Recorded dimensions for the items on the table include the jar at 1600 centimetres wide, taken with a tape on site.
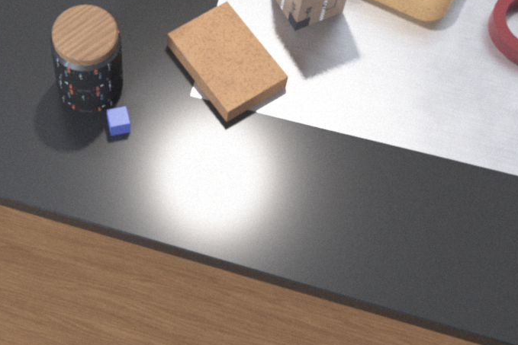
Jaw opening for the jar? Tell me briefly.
About 7.8 centimetres, going by the photo. Is 1600 centimetres a typo?
